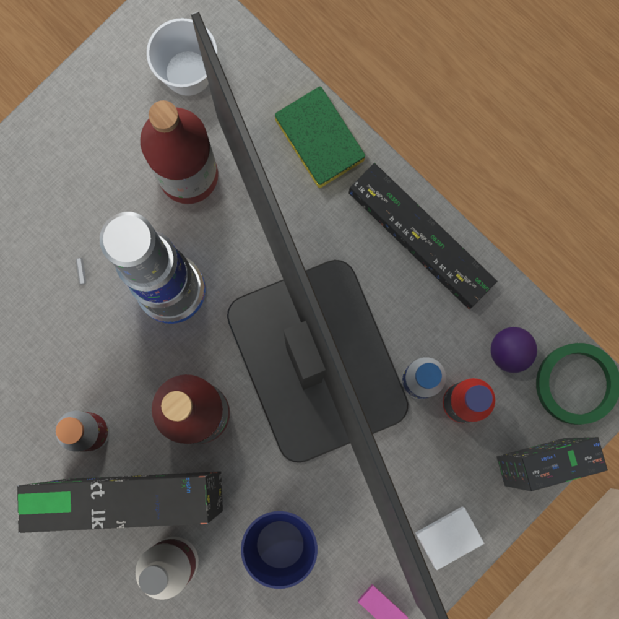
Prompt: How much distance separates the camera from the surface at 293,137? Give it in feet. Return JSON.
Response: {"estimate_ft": 5.4}

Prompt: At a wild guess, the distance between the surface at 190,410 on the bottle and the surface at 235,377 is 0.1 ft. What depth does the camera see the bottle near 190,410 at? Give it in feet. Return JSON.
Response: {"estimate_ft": 4.3}

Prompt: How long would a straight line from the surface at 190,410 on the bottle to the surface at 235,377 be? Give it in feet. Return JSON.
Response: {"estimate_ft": 1}

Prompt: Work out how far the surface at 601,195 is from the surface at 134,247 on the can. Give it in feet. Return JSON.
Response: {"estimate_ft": 5.1}

